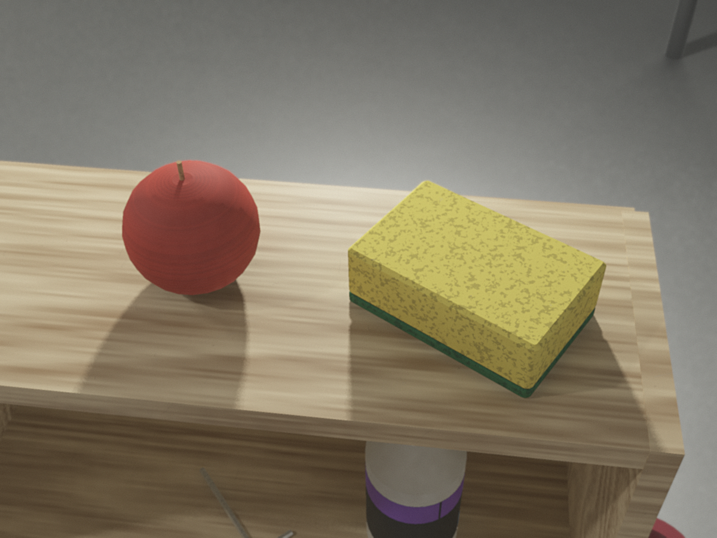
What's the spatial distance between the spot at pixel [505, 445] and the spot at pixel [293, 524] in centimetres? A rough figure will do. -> It comes to 24 cm.
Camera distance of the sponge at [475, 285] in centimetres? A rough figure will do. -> The sponge at [475, 285] sits about 40 cm away.
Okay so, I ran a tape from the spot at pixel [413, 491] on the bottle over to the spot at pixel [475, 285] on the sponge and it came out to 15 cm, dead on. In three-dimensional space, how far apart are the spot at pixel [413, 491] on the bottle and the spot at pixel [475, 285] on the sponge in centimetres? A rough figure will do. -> From what you told me, 15 cm.
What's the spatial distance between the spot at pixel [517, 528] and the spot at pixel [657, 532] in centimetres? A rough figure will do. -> I get 27 cm.
